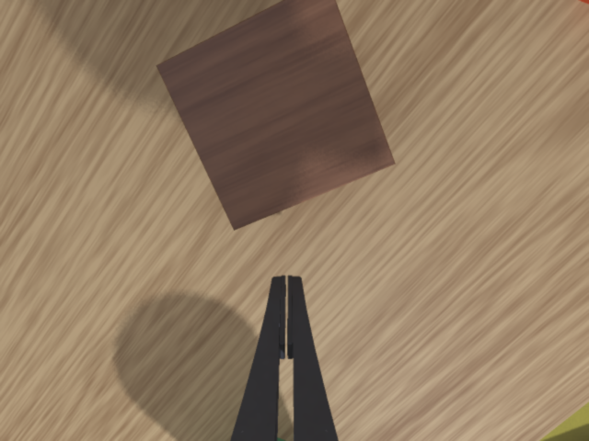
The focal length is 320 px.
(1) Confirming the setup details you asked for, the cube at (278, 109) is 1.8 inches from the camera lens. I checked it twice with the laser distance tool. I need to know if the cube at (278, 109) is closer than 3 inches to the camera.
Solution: yes
